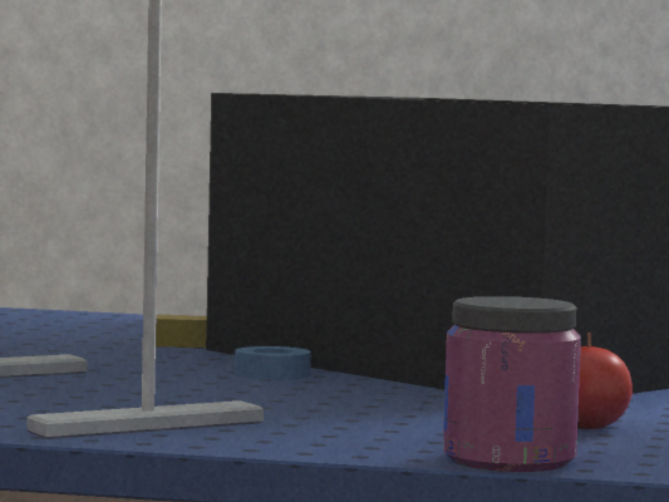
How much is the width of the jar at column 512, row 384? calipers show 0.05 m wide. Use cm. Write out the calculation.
Physical size ≈ 5.0 cm (as stated)
Answer: 5.0 cm
